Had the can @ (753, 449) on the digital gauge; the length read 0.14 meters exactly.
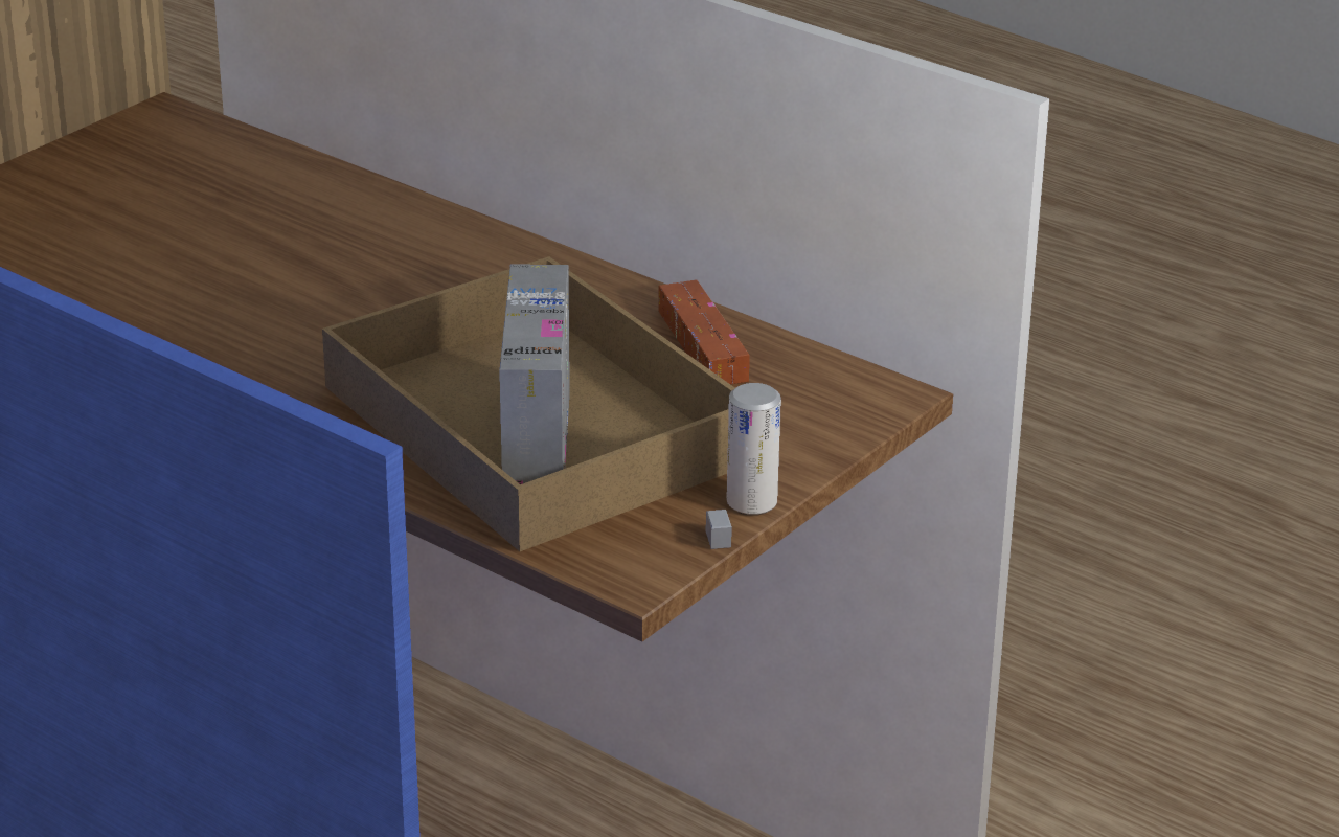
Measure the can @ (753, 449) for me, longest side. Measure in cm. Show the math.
Real size = 14.0 cm (given)
There's nothing to calculate: the length is 14.0 cm.
